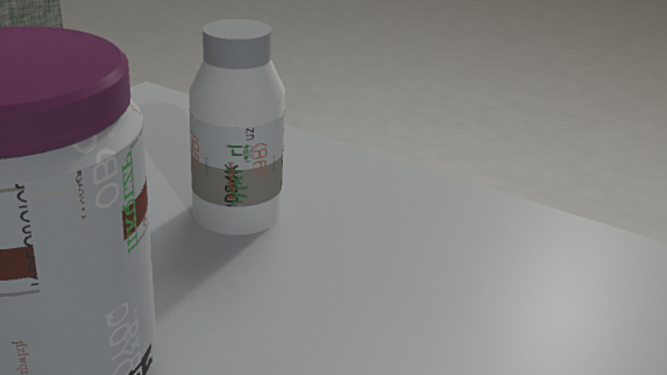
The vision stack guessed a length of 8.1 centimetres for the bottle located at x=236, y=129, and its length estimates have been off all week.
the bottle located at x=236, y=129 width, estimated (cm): 4.1
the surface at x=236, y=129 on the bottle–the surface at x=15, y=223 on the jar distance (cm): 14.5
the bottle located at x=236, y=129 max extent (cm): 9.7
